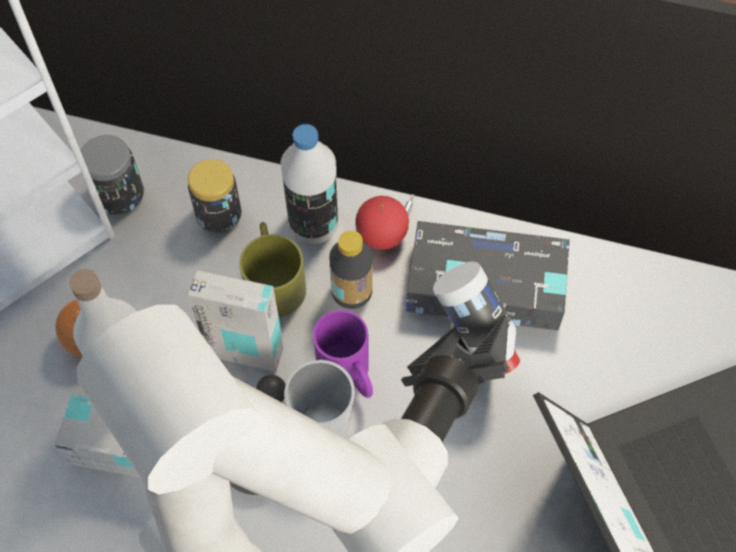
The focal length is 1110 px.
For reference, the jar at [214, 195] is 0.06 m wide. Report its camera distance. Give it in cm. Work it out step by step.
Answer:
Real size ≈ 6.0 cm, as given
Edge pixels: (191, 202), (236, 189)
Size in the image = √((236 − 191)² + (202 − 189)²) = 47 px
Distance from the camera = focal length × real size ÷ size in the image = 1110 × 6.0 ÷ 47 = 141.7 cm
